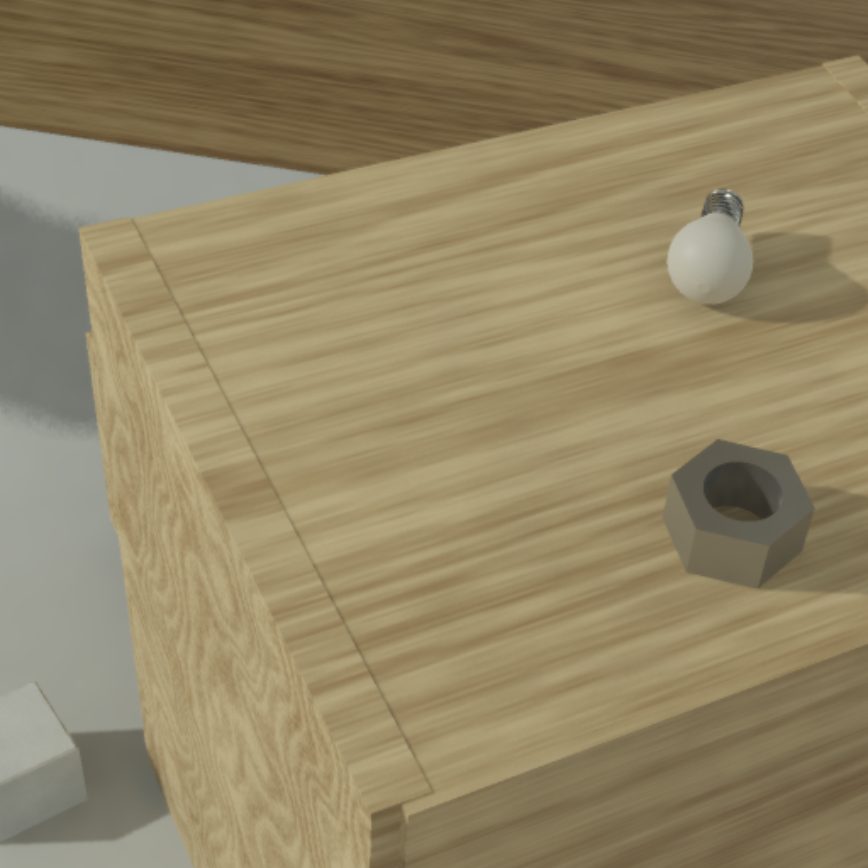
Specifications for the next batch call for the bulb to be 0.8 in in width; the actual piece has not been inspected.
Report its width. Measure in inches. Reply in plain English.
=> The span of the bulb from edge to edge is 0.9 in.
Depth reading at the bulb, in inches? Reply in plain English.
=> The range from the camera to the bulb is 20.5 in.
